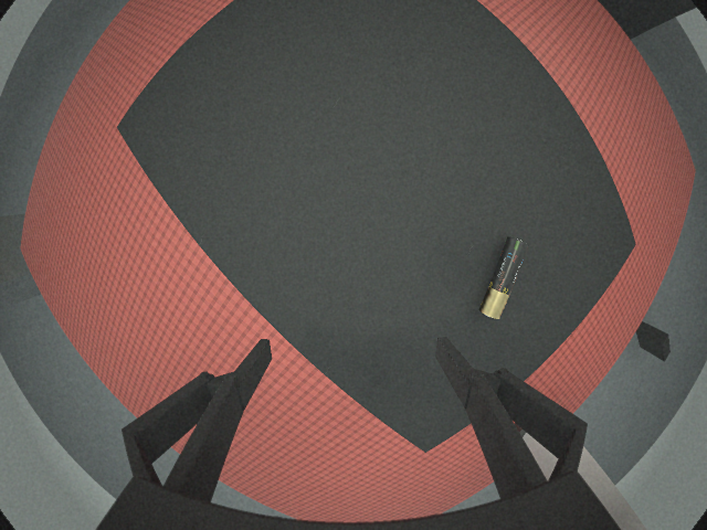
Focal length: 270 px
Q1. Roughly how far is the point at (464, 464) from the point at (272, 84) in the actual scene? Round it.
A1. About 19in.

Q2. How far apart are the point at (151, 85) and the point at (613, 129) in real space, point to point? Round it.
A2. approx 21in

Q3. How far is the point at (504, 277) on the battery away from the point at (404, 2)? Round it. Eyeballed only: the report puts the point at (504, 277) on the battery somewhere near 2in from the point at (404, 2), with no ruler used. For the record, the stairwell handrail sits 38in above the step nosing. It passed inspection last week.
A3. 11in

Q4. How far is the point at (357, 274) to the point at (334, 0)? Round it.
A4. My estimate is 11in.

